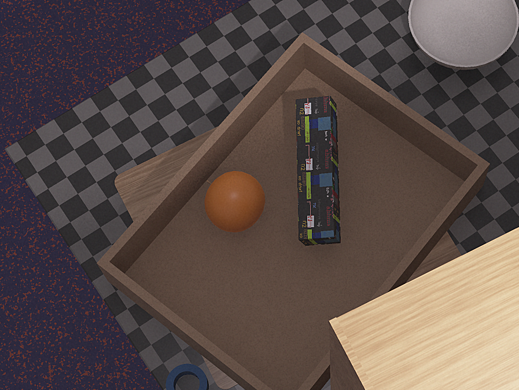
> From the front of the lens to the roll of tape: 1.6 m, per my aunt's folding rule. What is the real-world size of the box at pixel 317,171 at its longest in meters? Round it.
About 0.2 m
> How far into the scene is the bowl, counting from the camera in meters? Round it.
About 1.8 m
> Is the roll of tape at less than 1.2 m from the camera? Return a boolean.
False
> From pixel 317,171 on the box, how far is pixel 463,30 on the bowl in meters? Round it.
About 0.3 m
